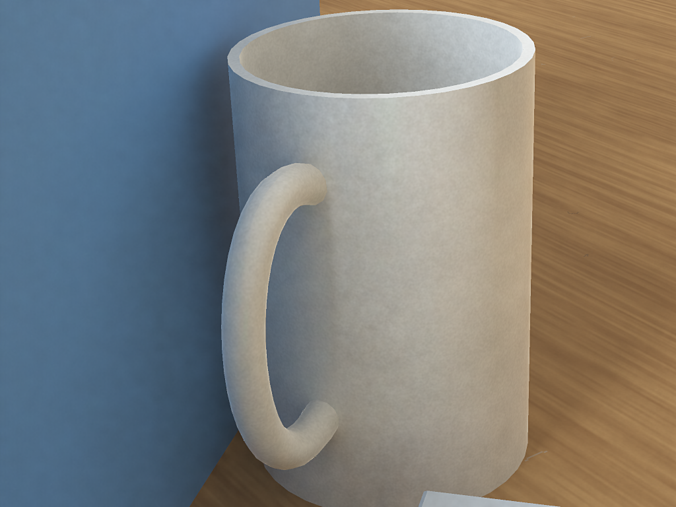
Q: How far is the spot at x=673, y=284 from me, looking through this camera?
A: 464 millimetres.
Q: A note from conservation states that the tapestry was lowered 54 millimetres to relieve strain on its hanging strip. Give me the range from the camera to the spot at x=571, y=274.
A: 474 millimetres.
